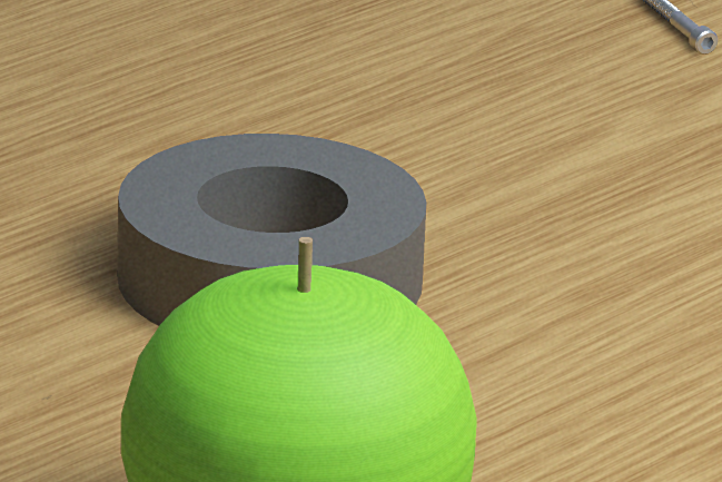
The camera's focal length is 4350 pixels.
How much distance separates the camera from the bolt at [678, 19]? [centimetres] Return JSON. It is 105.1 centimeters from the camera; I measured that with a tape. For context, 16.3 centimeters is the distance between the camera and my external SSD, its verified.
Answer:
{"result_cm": 105.1}
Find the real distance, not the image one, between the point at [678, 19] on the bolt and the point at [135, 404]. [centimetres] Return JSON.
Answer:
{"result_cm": 29.5}
